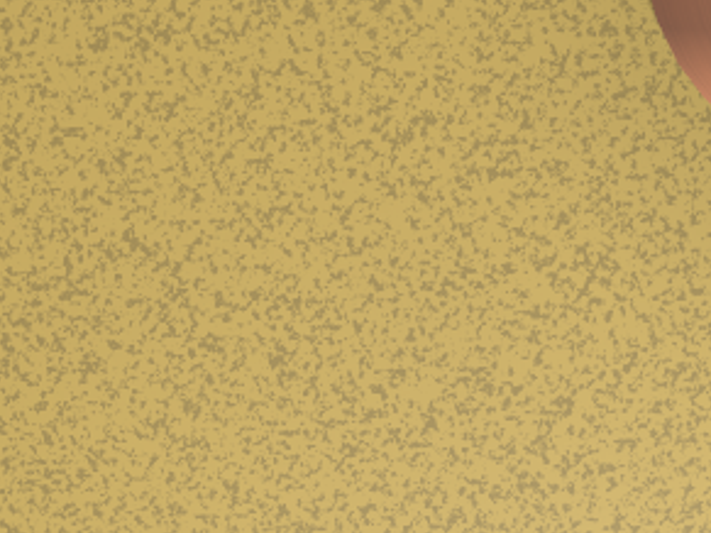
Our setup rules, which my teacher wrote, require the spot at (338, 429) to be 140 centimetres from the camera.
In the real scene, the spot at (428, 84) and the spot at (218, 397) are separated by 7.2 centimetres, point to point.
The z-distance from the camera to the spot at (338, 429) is 26.6 centimetres.
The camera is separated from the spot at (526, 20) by 25.5 centimetres.
